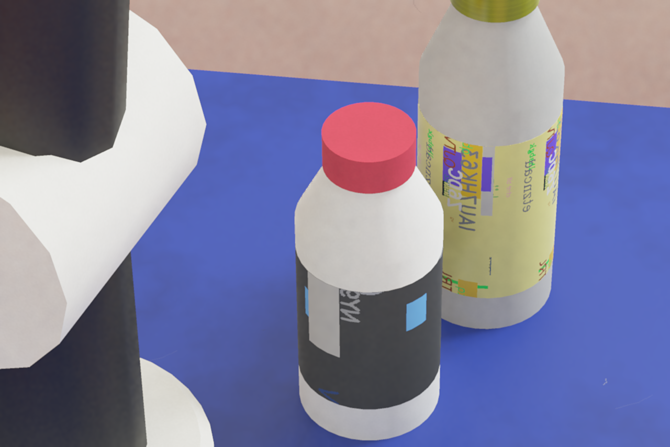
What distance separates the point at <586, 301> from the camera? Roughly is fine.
approximately 90 cm

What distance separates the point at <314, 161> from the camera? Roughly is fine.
approximately 96 cm

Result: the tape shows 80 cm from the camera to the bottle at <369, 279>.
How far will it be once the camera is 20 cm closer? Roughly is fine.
60 cm

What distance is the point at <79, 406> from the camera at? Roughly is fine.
approximately 75 cm

